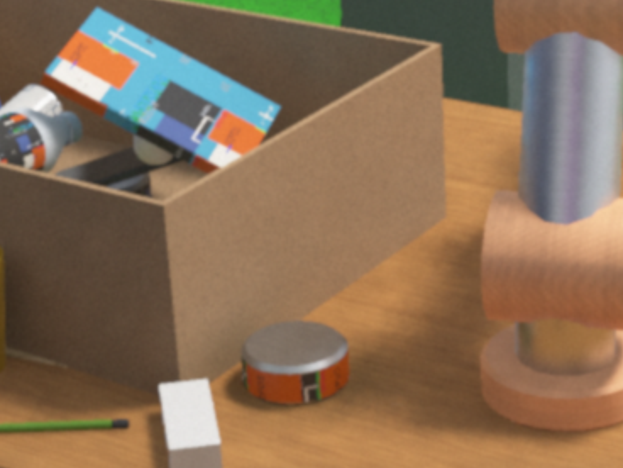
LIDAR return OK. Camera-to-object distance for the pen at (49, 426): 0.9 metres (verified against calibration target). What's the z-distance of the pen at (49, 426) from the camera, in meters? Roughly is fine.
0.9
